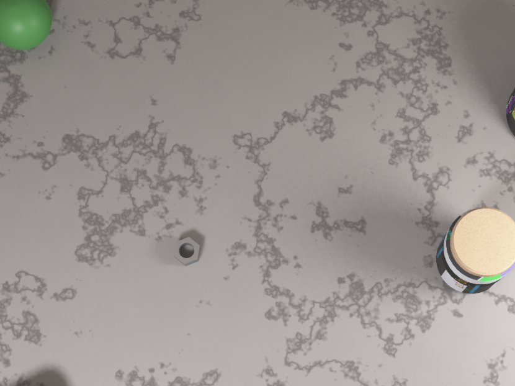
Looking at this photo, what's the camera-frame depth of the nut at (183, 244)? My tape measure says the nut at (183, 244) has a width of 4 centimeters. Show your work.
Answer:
Actual size = 4.0 cm (from the question)
Edges: (175, 242), (198, 260)
Size in the image = √((198 − 175)² + (260 − 242)²) = 29 px
Focal length ≈ 1130 px
Depth = focal length × actual size / size in the image = 1130 × 4.0 / 29 = 155.9 cm
